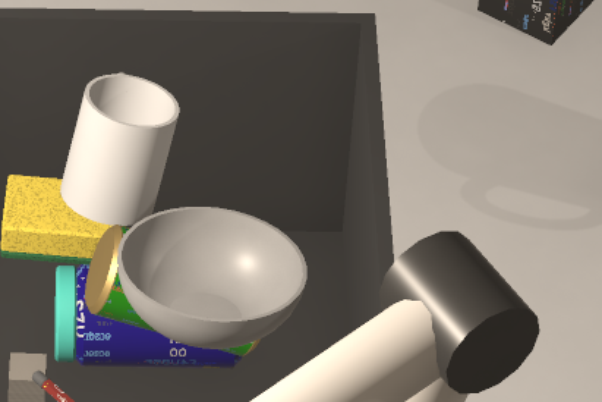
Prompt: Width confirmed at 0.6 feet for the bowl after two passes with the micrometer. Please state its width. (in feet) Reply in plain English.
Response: 0.6 feet, going by the figure you gave.

